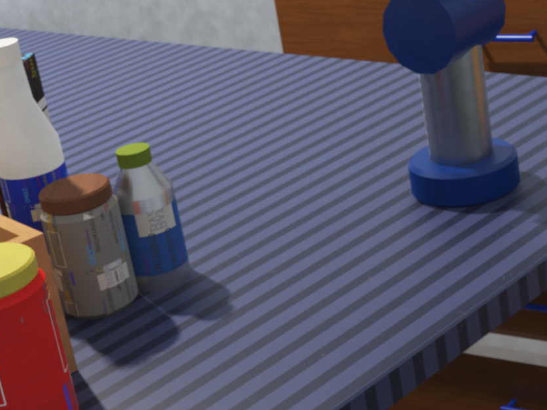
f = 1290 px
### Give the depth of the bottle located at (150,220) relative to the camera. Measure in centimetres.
112.4 cm

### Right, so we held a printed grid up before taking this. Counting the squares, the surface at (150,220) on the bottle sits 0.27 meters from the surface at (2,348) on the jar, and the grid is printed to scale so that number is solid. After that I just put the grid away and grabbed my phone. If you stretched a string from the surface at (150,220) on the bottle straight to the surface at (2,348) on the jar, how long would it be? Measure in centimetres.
27 cm

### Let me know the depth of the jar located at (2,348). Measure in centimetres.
92.8 cm

